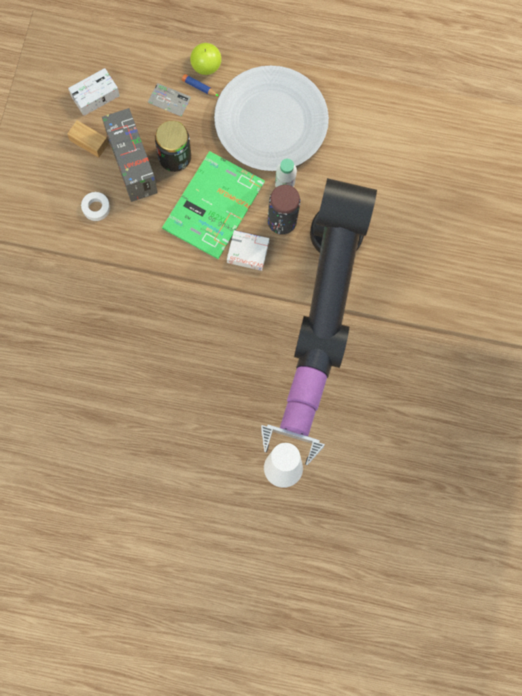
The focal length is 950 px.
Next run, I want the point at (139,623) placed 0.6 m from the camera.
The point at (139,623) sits 2.61 m from the camera.
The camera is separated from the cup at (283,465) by 1.86 m.
